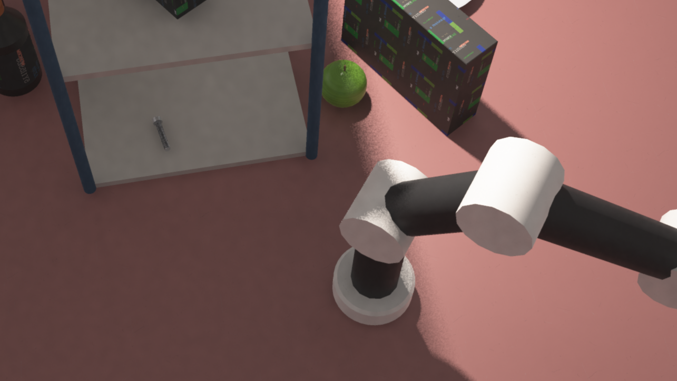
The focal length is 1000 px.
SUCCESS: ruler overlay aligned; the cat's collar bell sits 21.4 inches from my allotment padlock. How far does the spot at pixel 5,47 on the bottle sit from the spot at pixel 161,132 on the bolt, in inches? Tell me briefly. roughly 8.7 inches
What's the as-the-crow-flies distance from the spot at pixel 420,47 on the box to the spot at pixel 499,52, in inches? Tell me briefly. ~8 inches
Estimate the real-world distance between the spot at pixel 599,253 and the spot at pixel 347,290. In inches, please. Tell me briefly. About 12.8 inches.
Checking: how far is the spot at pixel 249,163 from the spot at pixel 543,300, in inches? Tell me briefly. approx 16.3 inches
